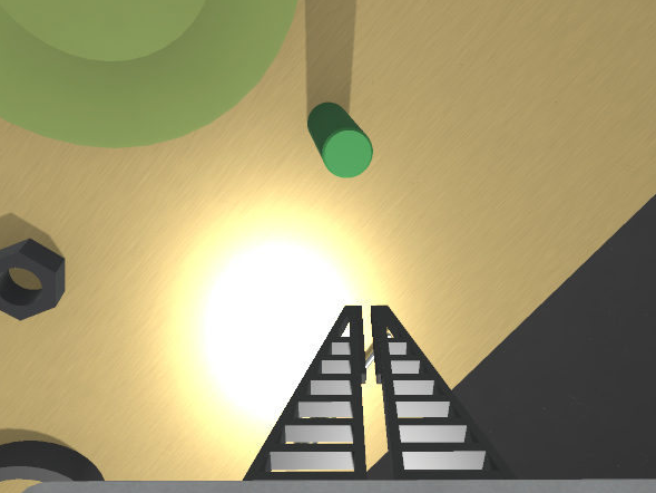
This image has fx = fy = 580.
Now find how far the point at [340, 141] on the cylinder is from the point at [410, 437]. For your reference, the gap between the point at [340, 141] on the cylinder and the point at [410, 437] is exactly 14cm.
14cm

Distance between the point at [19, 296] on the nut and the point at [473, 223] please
23.7cm

